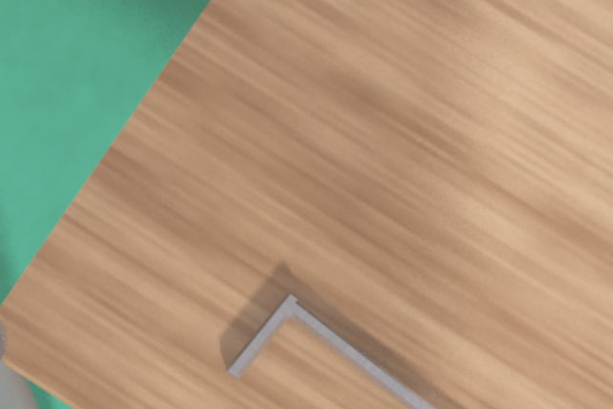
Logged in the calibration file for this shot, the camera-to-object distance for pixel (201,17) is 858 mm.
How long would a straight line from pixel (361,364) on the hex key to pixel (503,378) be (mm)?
~44 mm
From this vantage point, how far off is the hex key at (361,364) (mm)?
~827 mm
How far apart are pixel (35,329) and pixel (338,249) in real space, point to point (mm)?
~98 mm
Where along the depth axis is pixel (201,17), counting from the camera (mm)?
858 mm
